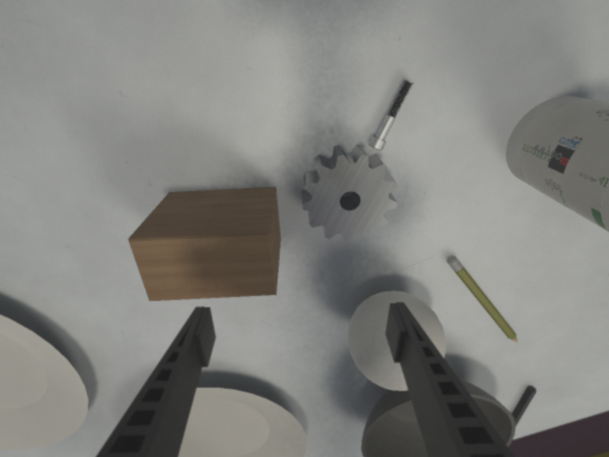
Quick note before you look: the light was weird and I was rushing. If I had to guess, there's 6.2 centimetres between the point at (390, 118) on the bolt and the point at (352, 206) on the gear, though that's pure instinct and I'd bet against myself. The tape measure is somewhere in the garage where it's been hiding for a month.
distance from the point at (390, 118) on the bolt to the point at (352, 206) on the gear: 5.5 centimetres
